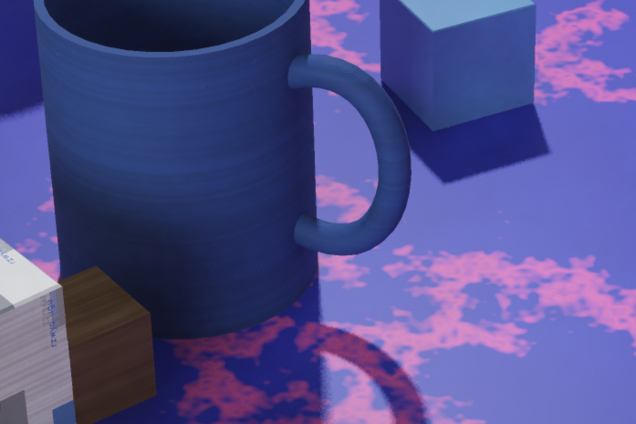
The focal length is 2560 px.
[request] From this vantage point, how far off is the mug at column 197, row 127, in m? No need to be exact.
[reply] 0.74 m
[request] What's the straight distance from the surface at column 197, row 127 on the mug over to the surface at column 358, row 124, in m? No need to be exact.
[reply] 0.15 m
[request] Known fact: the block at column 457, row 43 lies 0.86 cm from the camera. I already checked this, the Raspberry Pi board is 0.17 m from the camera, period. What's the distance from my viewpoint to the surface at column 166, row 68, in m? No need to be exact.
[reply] 0.73 m
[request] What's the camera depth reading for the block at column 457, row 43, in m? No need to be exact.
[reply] That 0.86 cm doesn't fit this picture. I'd estimate 0.86 m.
